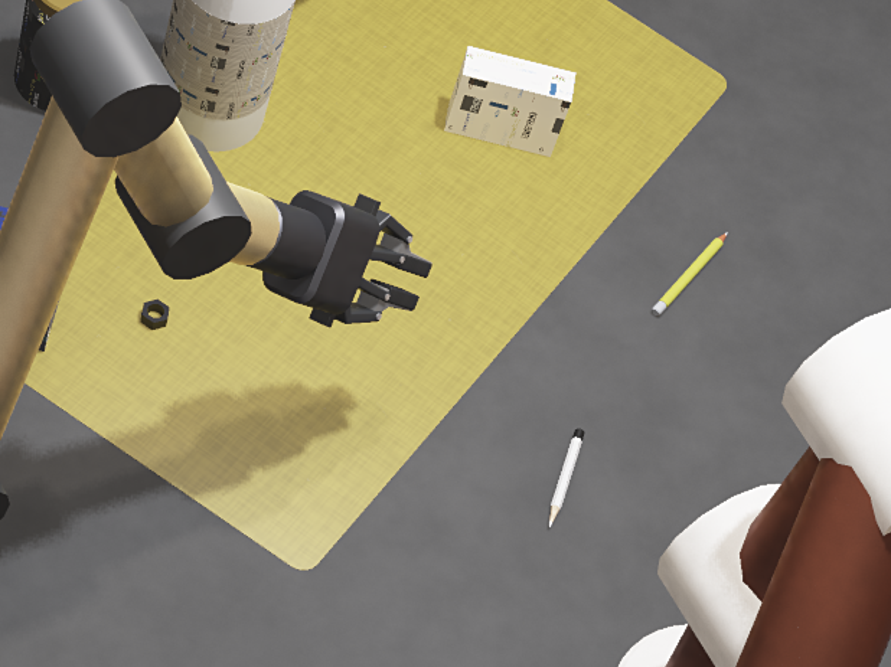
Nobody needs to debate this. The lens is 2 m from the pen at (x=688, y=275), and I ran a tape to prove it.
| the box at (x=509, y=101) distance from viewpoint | 1.99 m. |
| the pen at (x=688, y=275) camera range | 2 m. |
